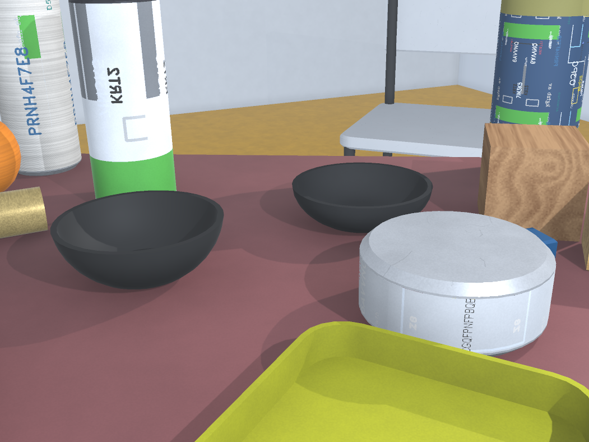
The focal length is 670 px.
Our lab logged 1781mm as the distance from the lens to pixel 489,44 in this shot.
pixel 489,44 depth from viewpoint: 1781mm
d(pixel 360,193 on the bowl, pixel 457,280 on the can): 181mm
